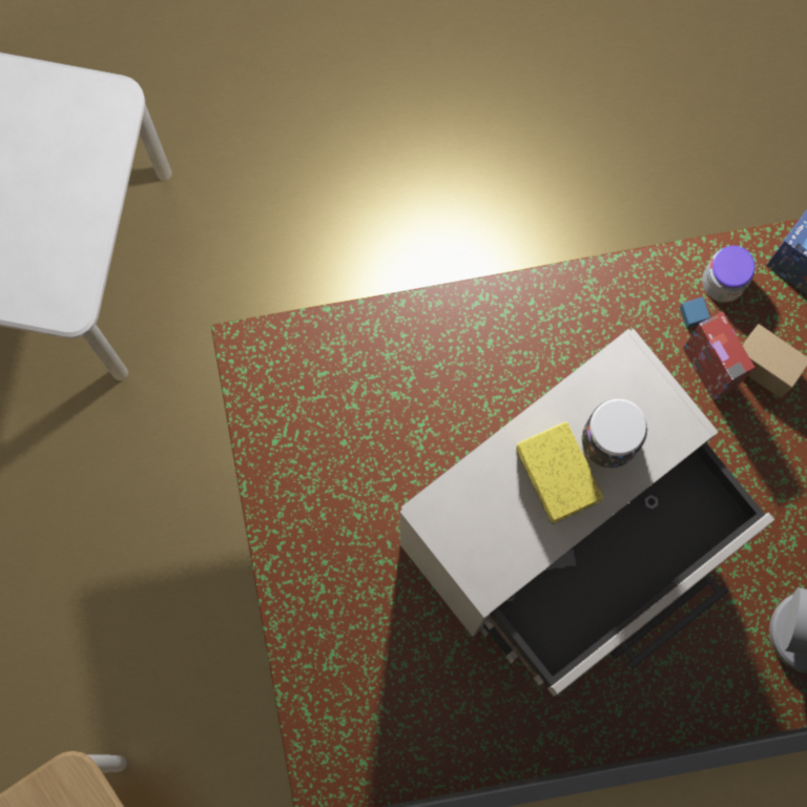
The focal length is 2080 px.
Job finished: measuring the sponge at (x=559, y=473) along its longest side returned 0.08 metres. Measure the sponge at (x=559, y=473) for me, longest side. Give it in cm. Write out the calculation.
Actual size ≈ 8.0 cm (given)
There's nothing to calculate: the length is 8.0 cm.
